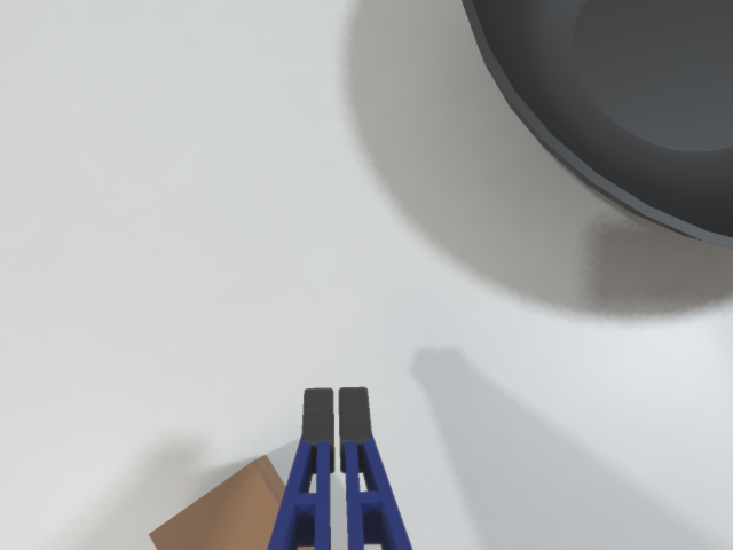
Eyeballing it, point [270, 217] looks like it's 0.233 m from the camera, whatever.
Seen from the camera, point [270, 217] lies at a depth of 0.194 m.
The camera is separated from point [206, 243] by 0.19 m.
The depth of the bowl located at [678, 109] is 0.209 m.
